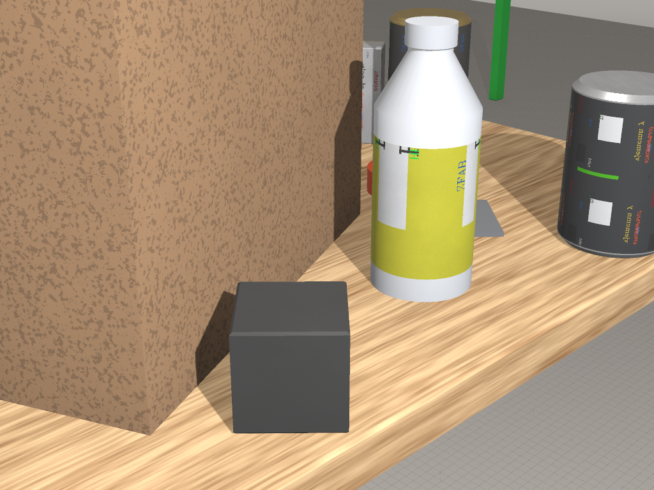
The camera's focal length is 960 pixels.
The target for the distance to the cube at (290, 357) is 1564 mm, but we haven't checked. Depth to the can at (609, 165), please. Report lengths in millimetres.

610

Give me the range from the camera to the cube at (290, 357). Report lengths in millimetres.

435

